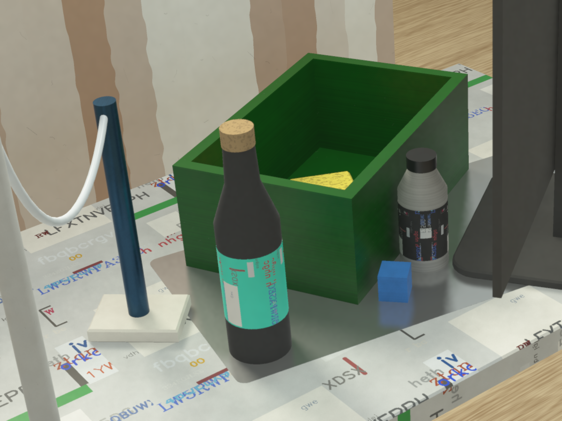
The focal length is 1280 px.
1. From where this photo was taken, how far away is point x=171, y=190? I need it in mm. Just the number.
1499
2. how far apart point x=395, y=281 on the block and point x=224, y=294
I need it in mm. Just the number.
180
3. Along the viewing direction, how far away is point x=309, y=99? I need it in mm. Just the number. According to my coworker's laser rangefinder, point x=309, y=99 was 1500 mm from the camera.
1500
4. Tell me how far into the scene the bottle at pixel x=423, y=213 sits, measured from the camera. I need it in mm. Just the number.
1257
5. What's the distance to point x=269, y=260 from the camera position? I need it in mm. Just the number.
1134
